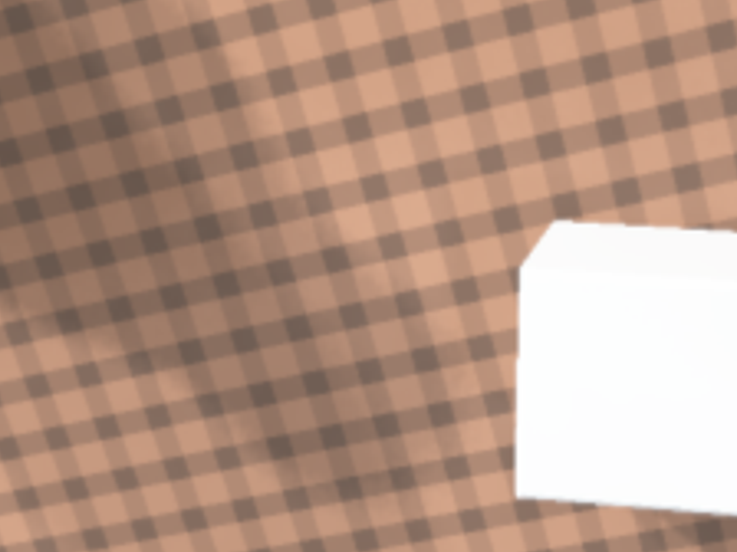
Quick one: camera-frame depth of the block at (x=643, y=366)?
18.7 centimeters.
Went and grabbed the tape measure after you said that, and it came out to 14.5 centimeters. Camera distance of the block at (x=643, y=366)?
14.5 centimeters.
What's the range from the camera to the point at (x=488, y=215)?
17.2 centimeters.
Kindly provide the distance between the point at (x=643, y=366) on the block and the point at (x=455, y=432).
4 centimeters.
